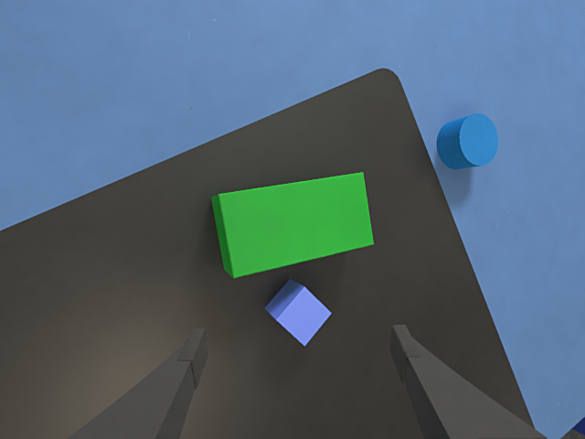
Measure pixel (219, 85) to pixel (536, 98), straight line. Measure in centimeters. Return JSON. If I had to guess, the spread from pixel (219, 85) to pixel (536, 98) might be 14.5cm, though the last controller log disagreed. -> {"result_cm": 34.3}
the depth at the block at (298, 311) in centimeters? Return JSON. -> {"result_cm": 23.7}
